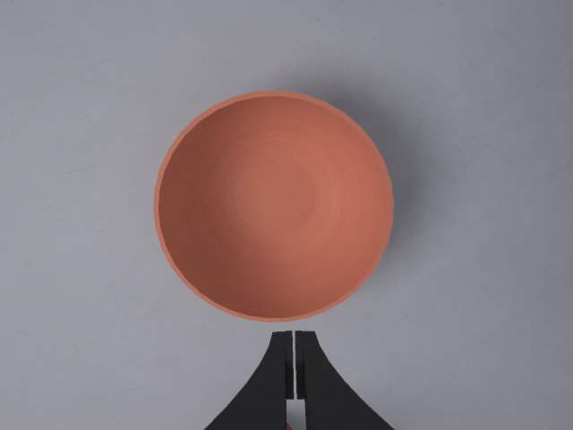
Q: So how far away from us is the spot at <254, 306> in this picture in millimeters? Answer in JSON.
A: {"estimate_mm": 269}
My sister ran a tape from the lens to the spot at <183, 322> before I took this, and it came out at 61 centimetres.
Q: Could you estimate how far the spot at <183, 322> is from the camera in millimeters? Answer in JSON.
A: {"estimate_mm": 610}
